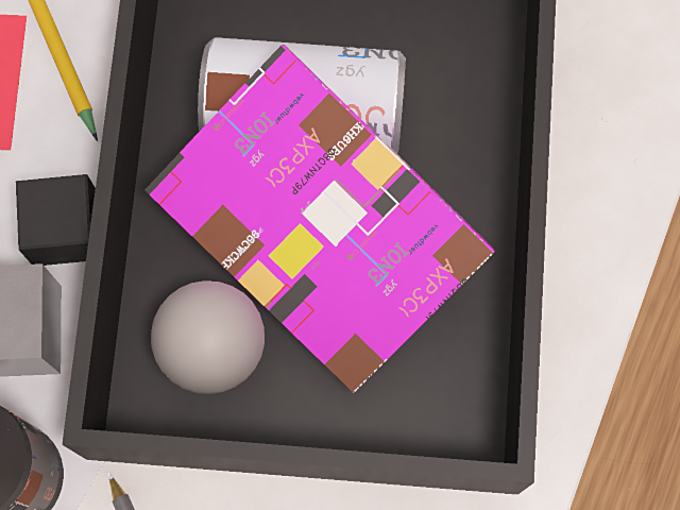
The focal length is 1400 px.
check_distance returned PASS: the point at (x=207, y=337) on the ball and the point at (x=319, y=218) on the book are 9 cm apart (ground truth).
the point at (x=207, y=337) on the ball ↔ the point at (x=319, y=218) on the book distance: 9 cm.
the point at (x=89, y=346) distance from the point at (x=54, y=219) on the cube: 9 cm.
